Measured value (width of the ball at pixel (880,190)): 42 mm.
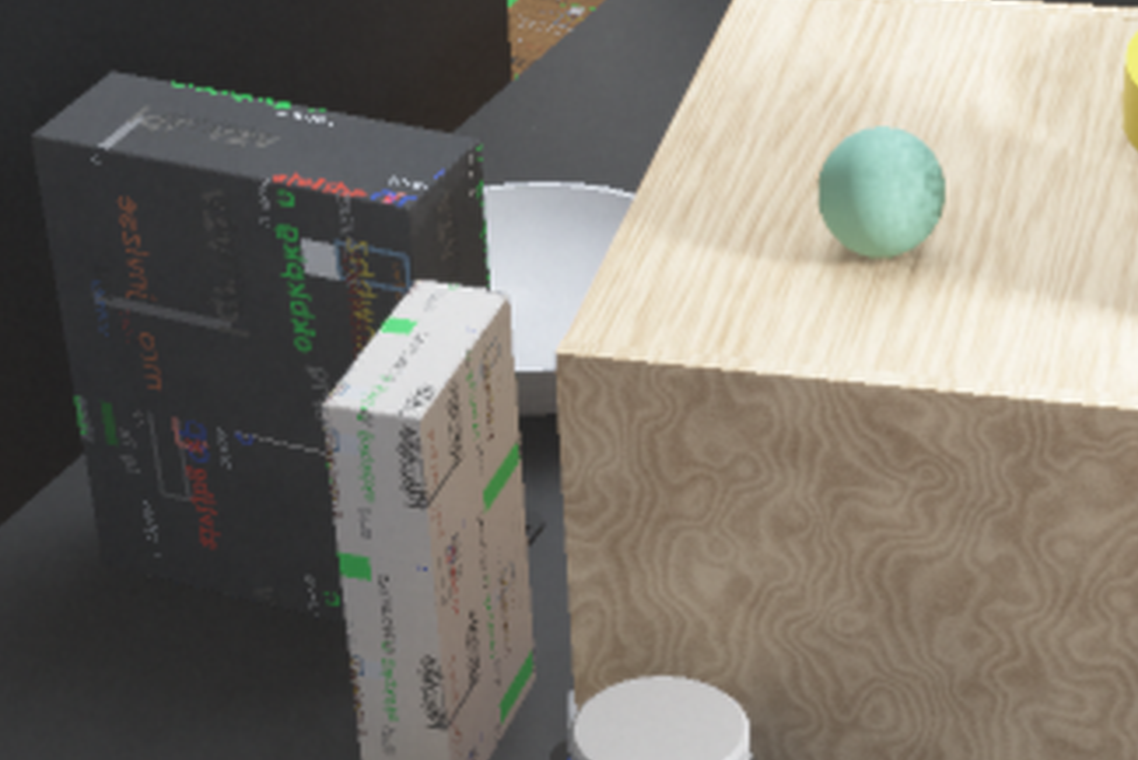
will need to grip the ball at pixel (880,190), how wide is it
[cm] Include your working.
True span ≈ 4.2 cm (given)
No estimate is needed, so the answer is 4.2 cm.
